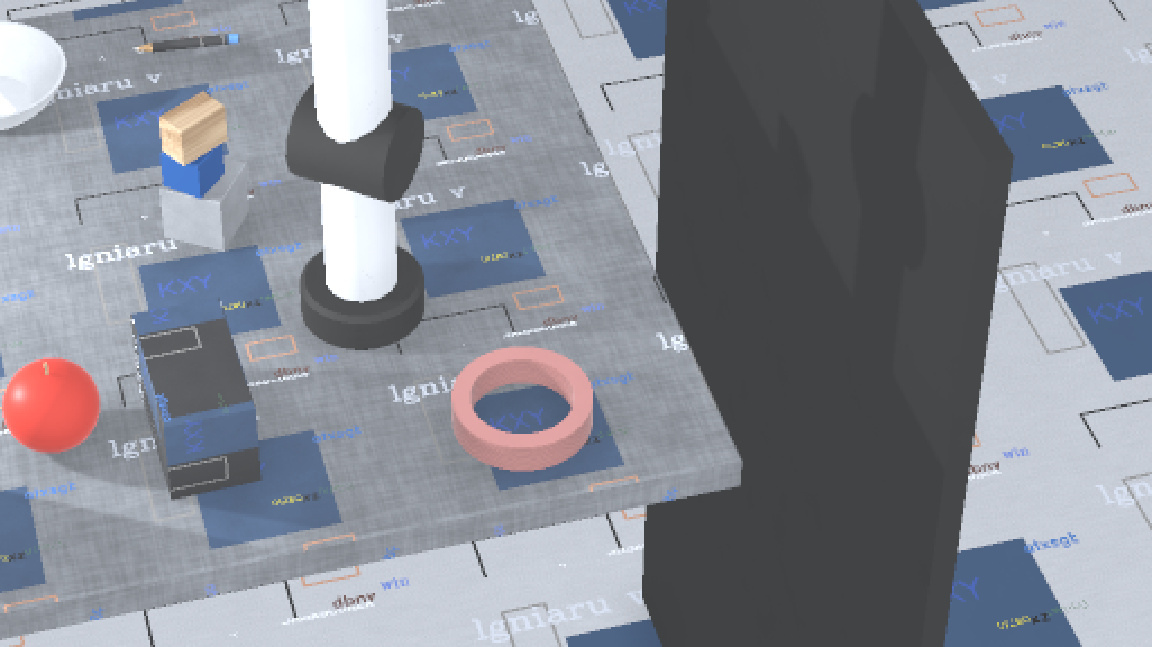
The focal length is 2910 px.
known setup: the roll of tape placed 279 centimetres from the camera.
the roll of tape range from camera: 279 centimetres
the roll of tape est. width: 14 centimetres
